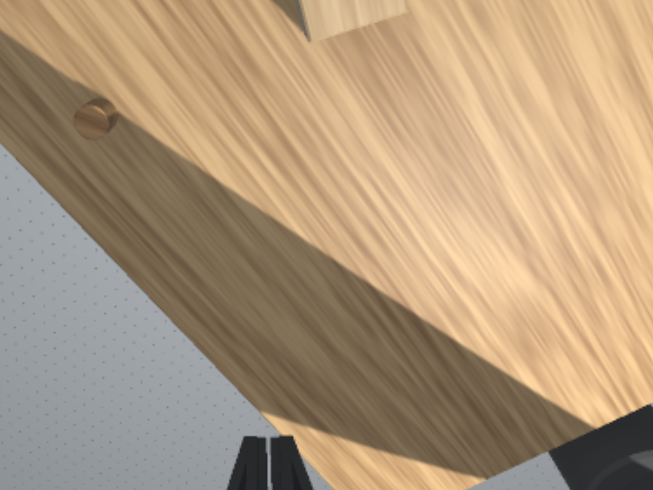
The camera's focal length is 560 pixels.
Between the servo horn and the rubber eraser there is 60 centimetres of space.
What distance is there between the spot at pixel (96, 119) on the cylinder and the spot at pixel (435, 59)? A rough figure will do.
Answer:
18 centimetres
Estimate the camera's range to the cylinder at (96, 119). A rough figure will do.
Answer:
28 centimetres
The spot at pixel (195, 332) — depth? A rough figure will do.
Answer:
37 centimetres
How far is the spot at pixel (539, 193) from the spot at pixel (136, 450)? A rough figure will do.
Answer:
154 centimetres
